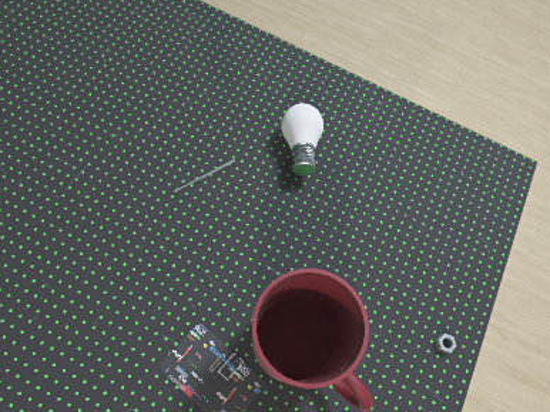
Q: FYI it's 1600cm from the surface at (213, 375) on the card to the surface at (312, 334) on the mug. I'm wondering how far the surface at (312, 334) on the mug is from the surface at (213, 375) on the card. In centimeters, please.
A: I think there's been a mix-up: it looks like 10cm, not 1600cm.
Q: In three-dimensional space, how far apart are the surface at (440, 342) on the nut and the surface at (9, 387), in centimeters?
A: 40cm
